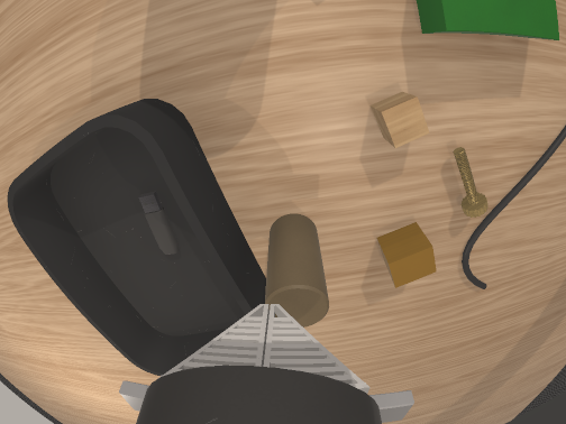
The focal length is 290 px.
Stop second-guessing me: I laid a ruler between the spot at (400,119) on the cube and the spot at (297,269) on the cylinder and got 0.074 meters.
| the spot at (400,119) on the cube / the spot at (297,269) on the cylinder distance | 0.074 meters. |
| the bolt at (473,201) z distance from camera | 0.136 meters. |
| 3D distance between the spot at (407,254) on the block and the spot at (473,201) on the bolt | 0.049 meters. |
